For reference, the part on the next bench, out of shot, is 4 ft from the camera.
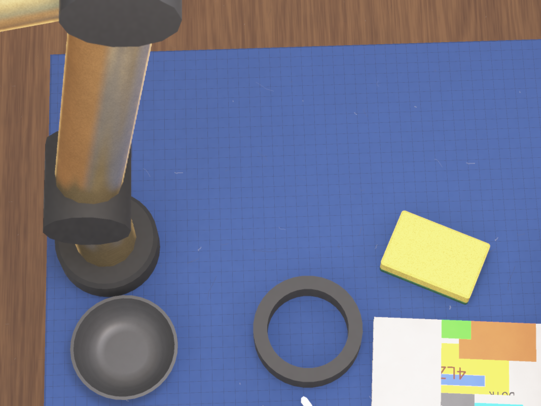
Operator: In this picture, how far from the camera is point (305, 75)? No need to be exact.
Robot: About 5 ft.
